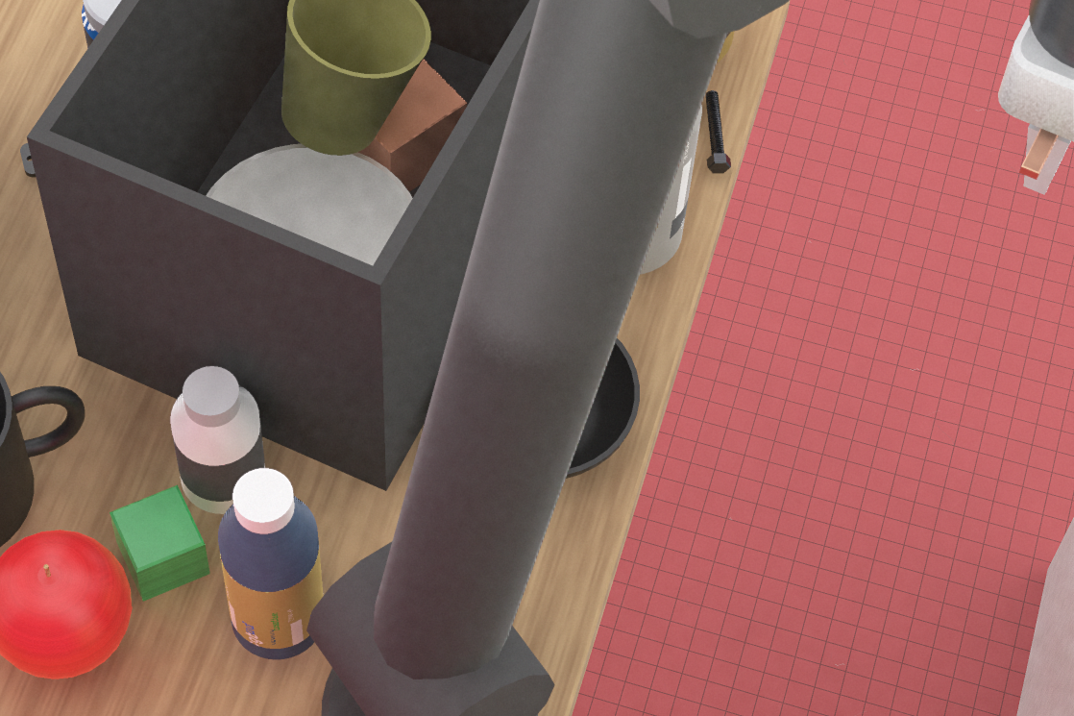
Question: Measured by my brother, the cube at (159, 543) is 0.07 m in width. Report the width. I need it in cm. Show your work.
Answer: True span ≈ 7.0 cm (from the question)
No estimate is needed, so the answer is 7.0 cm.
